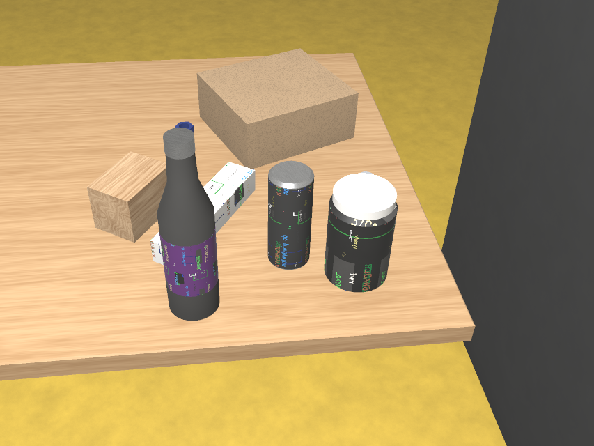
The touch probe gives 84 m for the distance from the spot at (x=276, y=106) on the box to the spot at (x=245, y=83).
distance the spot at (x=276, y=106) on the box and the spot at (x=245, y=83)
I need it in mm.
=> I think there's been a mix-up: it looks like 84 mm, not 84 m.
